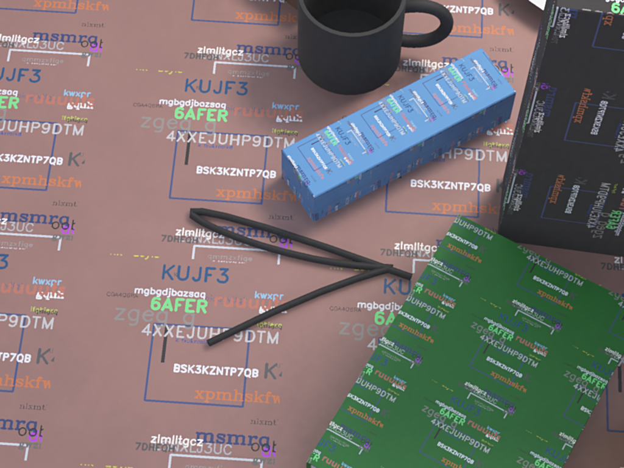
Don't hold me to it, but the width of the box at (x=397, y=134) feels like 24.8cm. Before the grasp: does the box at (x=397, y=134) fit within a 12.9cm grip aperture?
Yes

